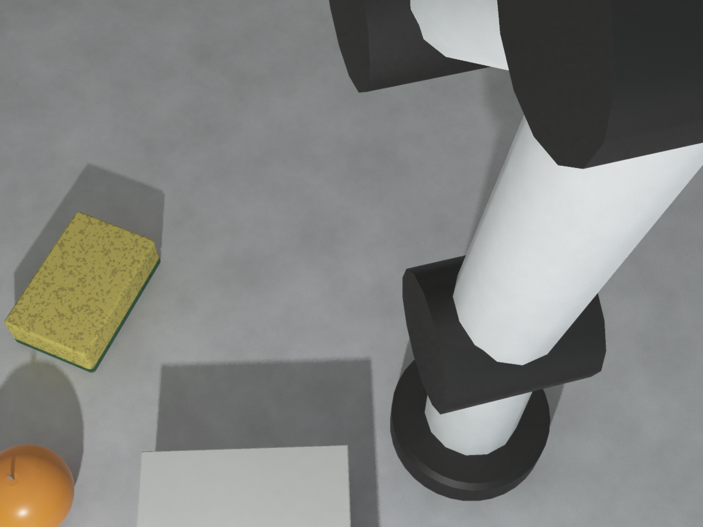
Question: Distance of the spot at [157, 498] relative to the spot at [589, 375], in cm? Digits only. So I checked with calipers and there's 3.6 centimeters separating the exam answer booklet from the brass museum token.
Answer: 30.1

